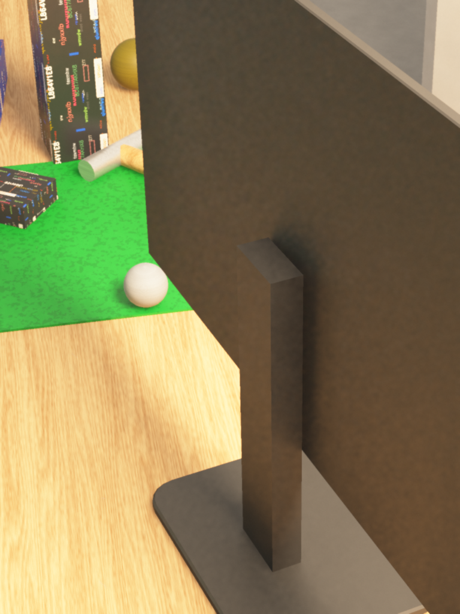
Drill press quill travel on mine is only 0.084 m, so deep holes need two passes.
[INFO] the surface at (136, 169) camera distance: 1.673 m
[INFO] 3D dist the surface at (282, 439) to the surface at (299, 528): 0.095 m
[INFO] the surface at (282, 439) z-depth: 1.063 m
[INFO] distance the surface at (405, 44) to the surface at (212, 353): 2.766 m
